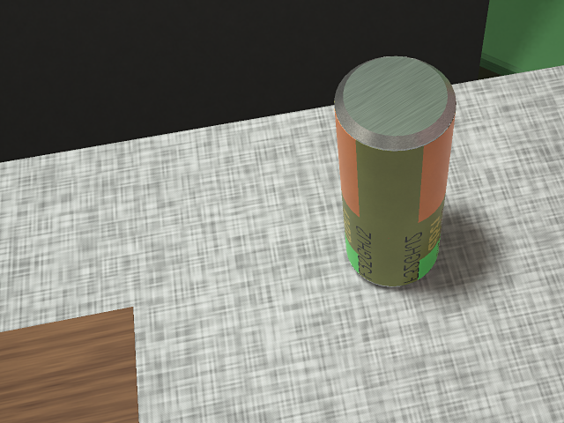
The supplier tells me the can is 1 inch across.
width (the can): 1 inch.
